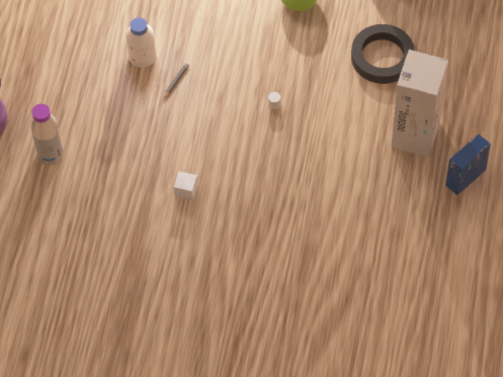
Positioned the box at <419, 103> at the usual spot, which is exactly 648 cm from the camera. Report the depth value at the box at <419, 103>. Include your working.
Depth = 648.0 cm (your figure)
There's nothing to calculate: the depth is 648.0 cm.
